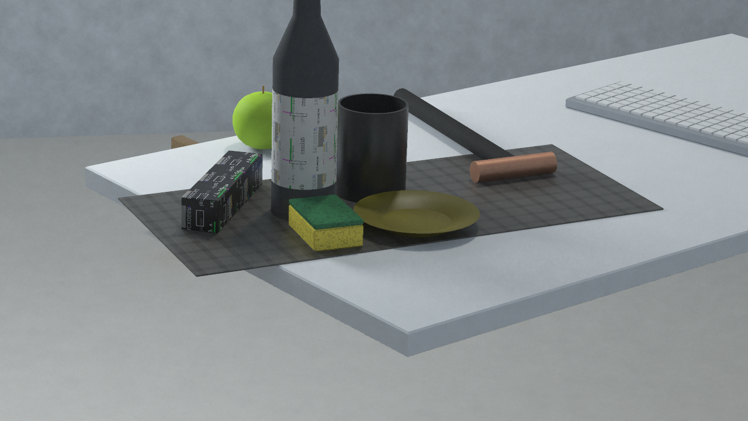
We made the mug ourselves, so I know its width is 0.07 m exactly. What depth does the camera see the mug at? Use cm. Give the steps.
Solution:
Actual size ≈ 7.0 cm (as stated)
Opposite edges: (337, 147), (407, 149)
Size in pixels = √((407 - 337)² + (149 - 147)²) = 70 px
Focal length ≈ 1940 px
Depth = focal length × actual size / size in pixels = 1940 × 7.0 / 70 = 194.0 cm
